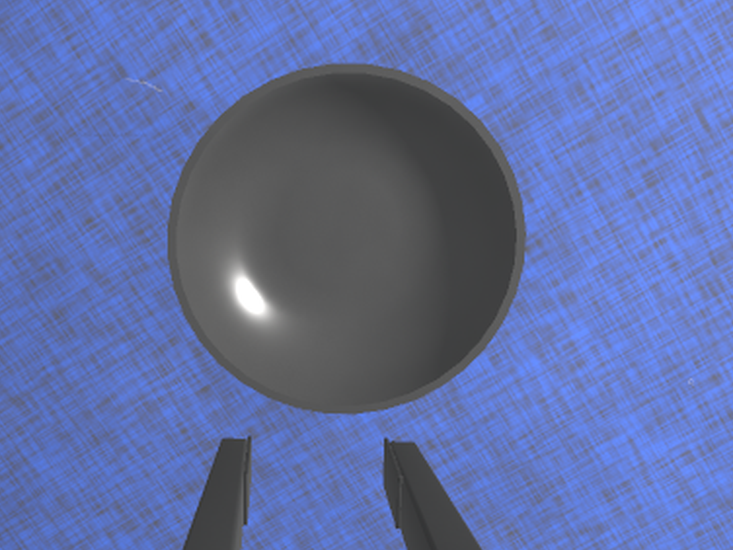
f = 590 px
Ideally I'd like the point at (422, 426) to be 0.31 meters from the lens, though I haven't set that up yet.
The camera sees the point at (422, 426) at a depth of 0.248 meters.
